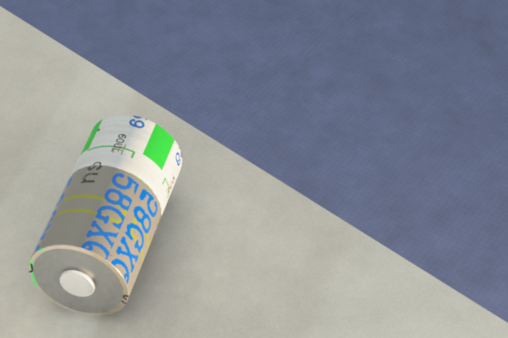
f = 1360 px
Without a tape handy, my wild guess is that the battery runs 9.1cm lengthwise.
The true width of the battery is 3.2cm.
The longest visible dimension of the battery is 6.9cm.
